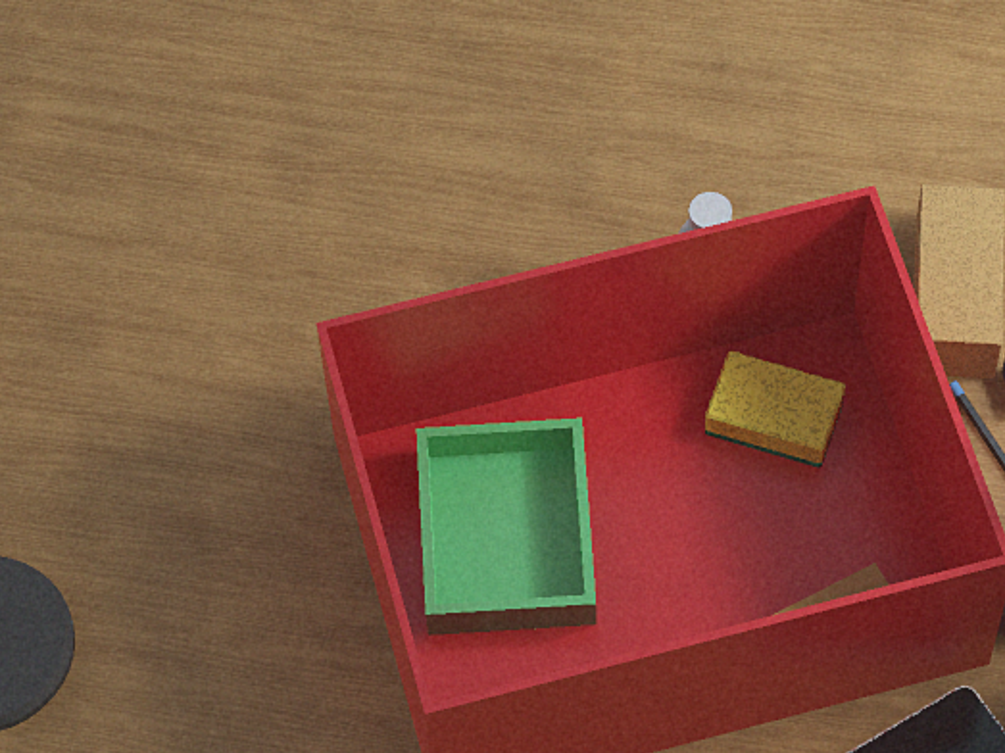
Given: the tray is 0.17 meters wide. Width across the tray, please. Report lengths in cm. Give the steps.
Actual span: about 17.0 cm (your figure)
So the width is 17.0 cm.
